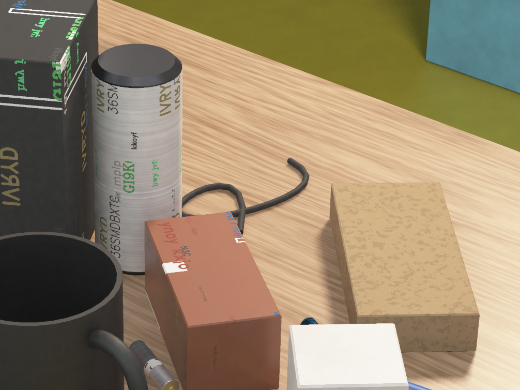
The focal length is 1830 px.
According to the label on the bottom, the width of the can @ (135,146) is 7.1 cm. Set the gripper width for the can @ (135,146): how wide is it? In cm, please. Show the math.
True size ≈ 7.1 cm (as stated)
There's nothing to calculate: the width is 7.1 cm.
